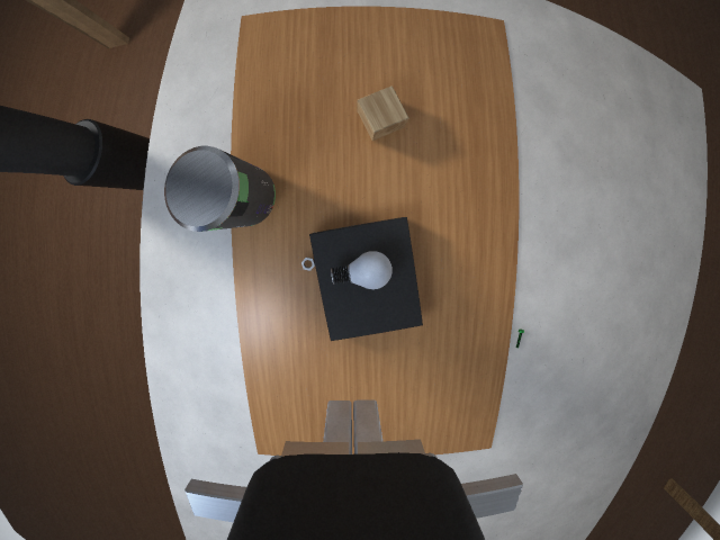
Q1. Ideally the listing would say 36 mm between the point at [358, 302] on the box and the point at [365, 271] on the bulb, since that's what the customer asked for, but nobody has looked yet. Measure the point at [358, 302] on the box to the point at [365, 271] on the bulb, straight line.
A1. I get 50 mm.

